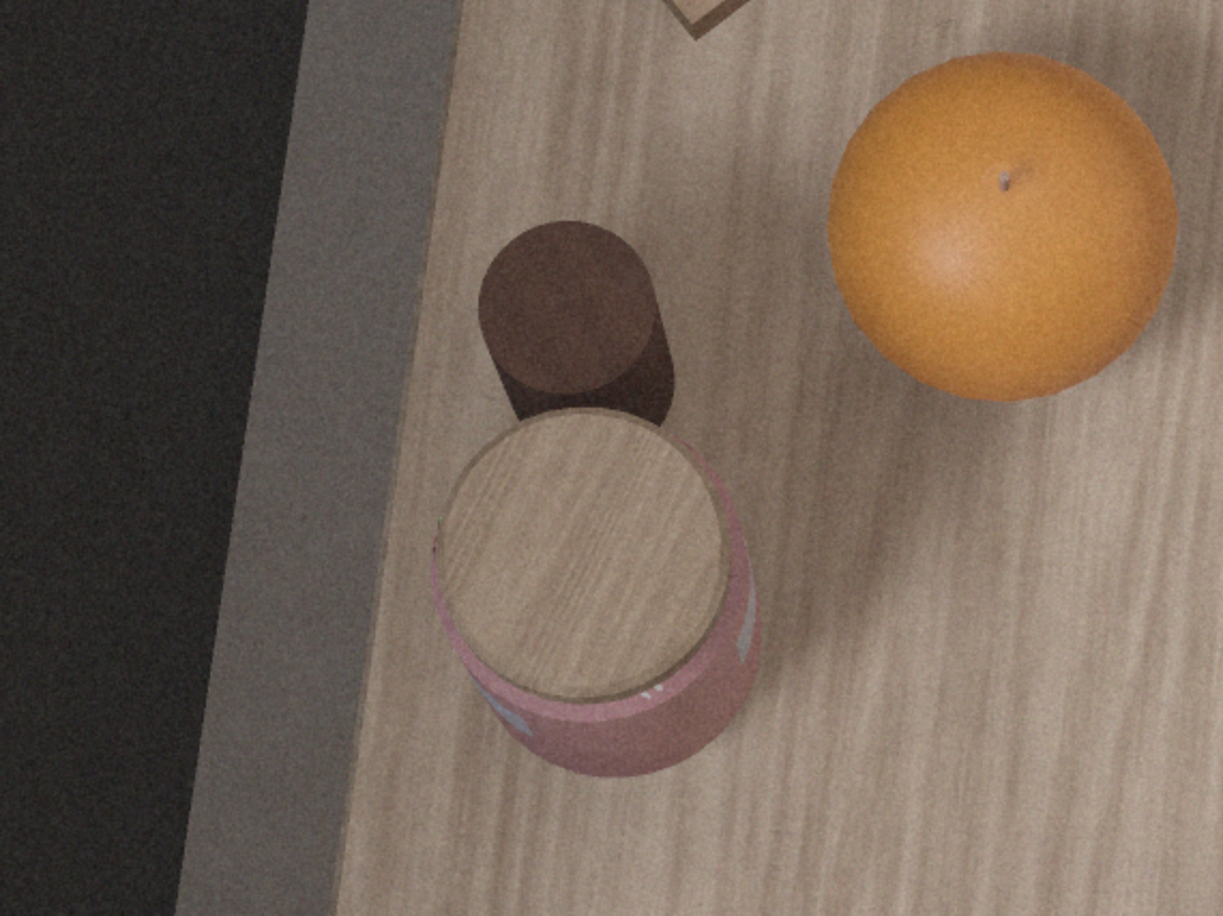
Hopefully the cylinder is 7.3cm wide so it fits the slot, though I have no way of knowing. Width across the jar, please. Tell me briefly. I'd say 6.9cm.
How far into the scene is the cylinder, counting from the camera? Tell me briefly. 115.6cm, roughly.
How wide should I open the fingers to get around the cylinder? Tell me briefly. I'd estimate 4.1cm.
